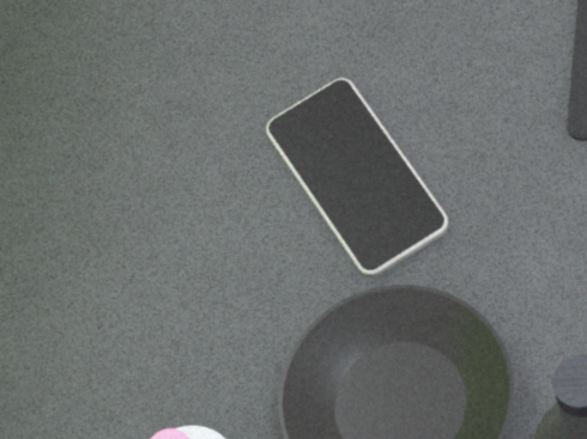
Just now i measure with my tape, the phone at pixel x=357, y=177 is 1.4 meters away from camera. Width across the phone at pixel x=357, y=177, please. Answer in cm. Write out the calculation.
Depth ~ 140.0 cm (given)
Endpoints: (315, 205), (398, 148)
Size in pixels = sqrt((398 - 315)**2 + (205 - 148)**2) = 101 px
Focal length ~ 2090 px
True size = depth * size in pixels / focal length = 140.0 * 101 / 2090 = 6.8 cm
